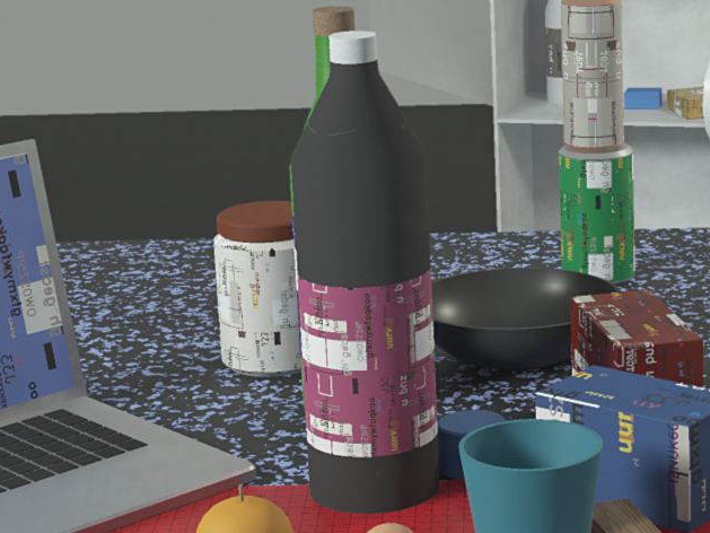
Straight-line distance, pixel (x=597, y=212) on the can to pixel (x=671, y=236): 0.2m.
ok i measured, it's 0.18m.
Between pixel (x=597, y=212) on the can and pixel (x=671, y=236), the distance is 0.18m.
